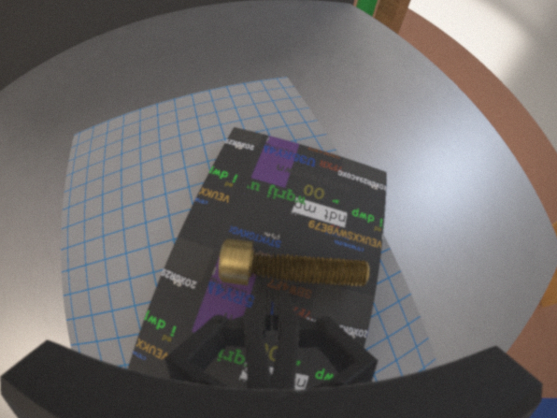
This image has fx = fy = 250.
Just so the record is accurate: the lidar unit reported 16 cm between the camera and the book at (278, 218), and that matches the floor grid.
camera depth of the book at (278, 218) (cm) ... 16
